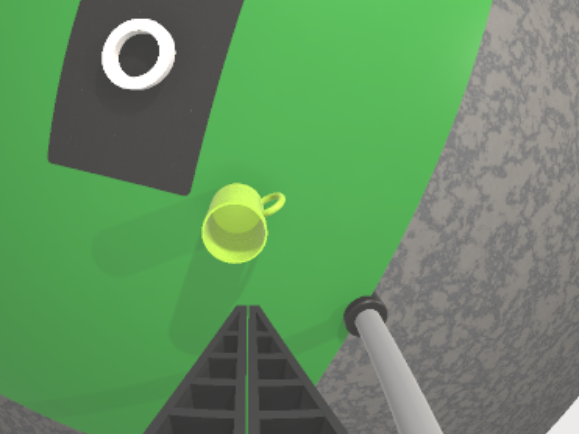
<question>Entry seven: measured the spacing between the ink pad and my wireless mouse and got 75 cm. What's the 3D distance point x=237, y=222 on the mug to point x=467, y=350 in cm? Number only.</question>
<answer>188.4</answer>
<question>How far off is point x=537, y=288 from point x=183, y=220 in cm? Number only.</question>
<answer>215.4</answer>
